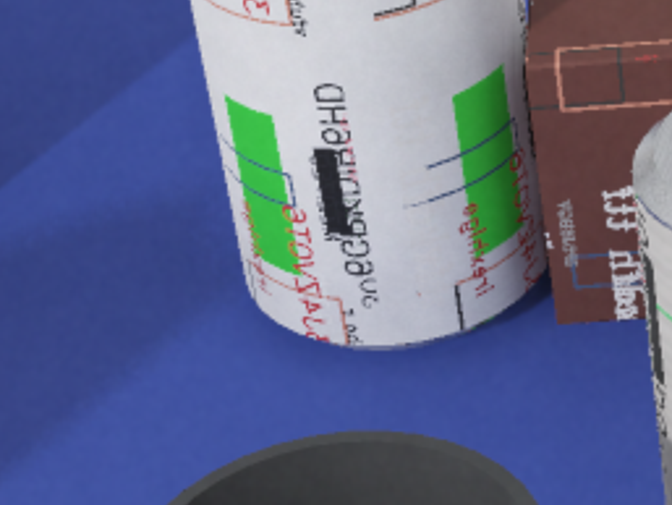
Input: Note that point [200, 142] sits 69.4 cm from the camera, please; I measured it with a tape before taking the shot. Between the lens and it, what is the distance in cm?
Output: 69.4
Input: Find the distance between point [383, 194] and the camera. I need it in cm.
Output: 59.5
